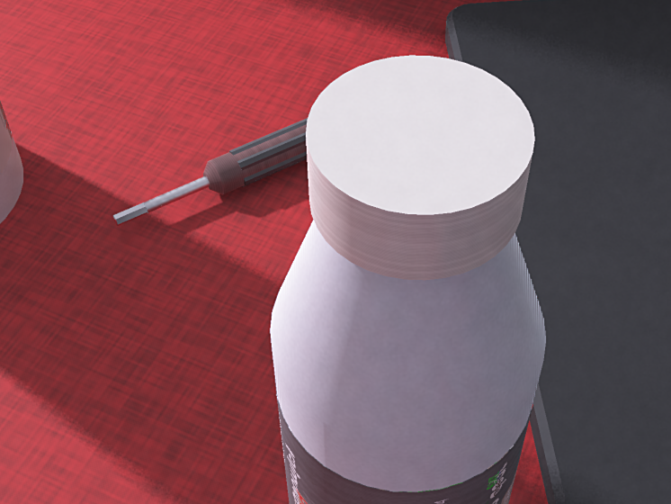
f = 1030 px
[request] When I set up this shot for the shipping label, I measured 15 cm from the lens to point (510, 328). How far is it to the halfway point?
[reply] 7.5 cm.
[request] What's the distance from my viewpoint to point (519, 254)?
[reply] About 15.2 cm.
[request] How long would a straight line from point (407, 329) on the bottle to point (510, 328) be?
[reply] About 1.7 cm.
